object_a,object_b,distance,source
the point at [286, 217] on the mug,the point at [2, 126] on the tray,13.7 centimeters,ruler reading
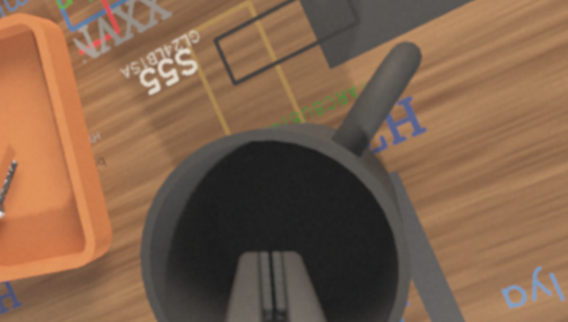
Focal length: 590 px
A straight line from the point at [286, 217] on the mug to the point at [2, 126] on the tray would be 13.7 centimeters long.
